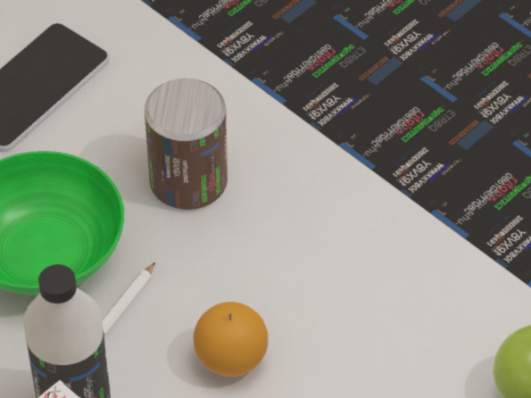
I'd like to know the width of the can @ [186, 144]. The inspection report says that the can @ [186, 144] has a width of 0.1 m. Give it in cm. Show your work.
Actual size = 10.0 cm (your figure)
There's nothing to calculate: the width is 10.0 cm.
